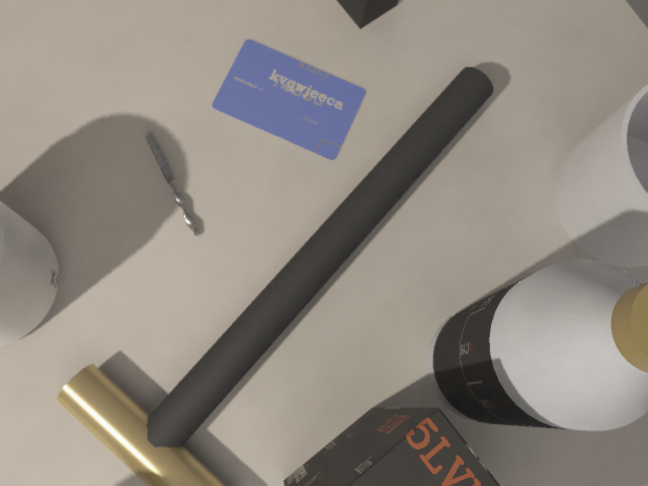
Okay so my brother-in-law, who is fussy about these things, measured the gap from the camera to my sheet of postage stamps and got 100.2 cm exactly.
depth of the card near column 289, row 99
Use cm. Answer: 43.9 cm
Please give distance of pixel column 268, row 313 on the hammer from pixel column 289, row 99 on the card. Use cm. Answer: 14.3 cm
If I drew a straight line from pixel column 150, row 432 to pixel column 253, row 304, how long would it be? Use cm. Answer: 8.8 cm
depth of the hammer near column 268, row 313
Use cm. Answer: 38.2 cm
